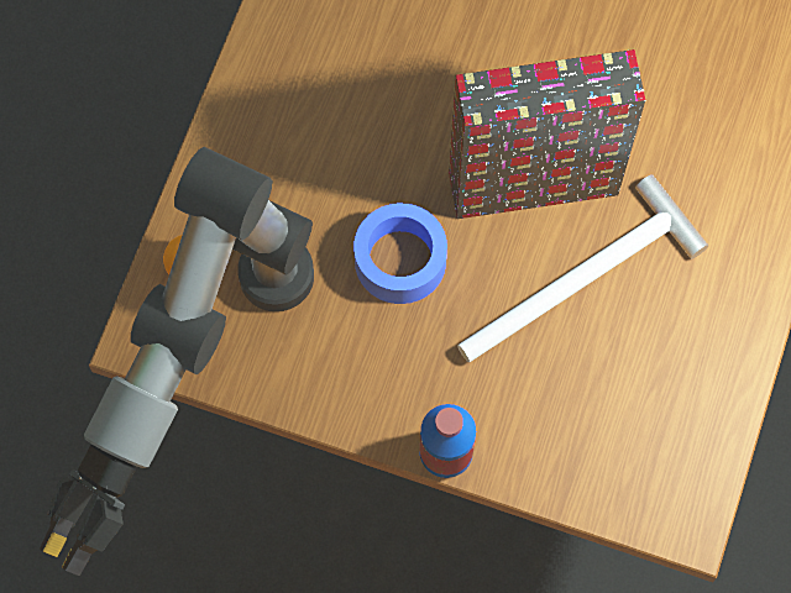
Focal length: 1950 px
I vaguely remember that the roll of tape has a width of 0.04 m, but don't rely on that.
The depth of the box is 2.14 m.
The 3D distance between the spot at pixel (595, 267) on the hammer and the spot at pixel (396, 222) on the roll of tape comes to 0.24 m.
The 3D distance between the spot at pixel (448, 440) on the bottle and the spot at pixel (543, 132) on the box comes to 0.35 m.
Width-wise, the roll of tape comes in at 0.11 m.
